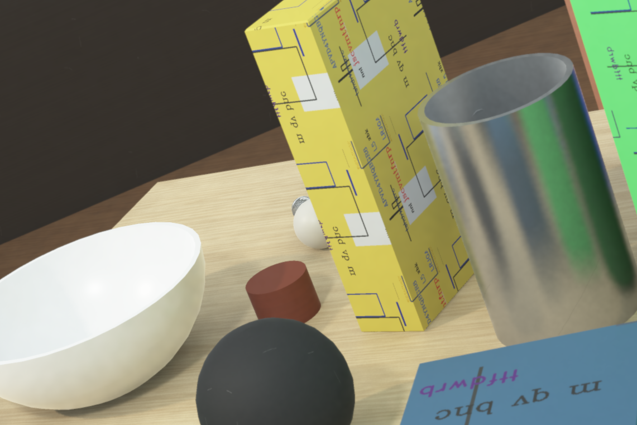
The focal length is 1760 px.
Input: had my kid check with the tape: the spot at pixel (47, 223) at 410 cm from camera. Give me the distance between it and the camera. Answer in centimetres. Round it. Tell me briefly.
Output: That's 410 cm.
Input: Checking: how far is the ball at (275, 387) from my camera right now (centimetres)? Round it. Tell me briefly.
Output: The depth is 71 cm.
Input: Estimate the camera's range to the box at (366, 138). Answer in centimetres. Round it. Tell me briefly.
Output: 79 cm from the camera.
